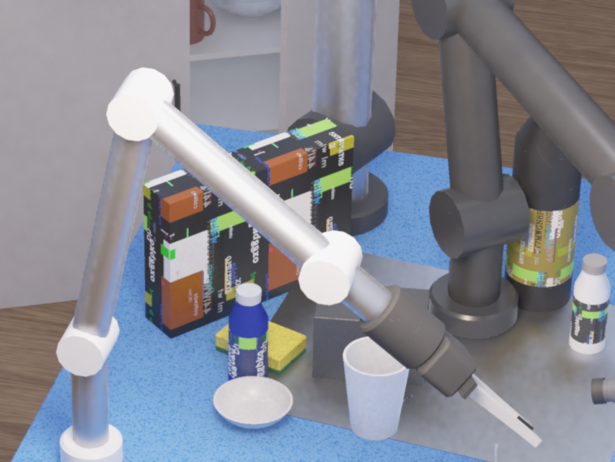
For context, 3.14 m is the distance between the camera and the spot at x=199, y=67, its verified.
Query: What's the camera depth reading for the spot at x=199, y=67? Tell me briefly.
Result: The stated value is 3.14 m.
